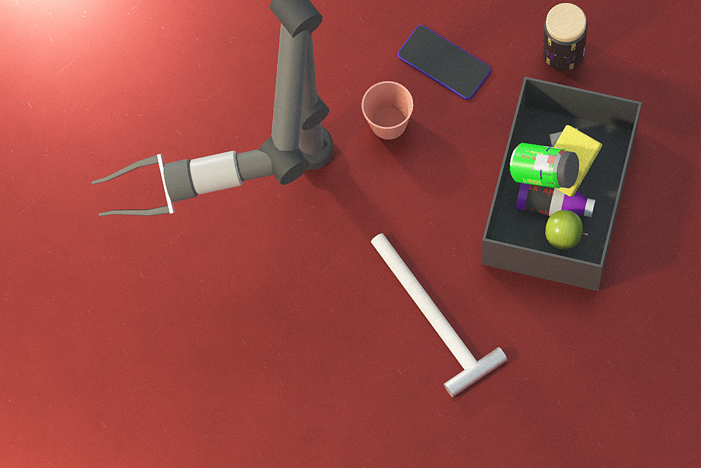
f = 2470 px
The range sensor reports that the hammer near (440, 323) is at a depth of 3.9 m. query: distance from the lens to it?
3.9 m.

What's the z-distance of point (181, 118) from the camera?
4.07 m.

